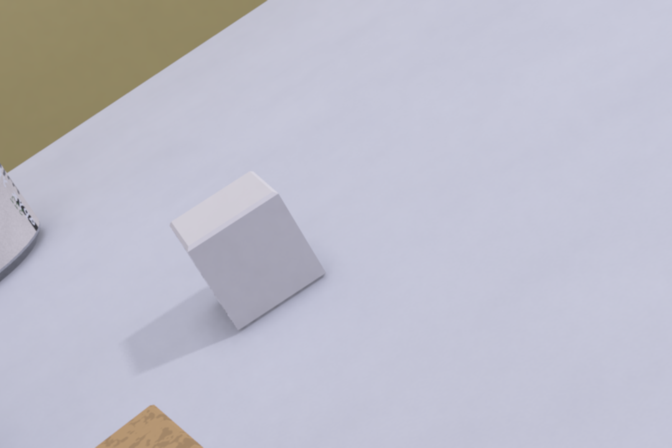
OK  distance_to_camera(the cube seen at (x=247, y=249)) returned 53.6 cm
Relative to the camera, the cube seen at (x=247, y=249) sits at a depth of 53.6 cm.
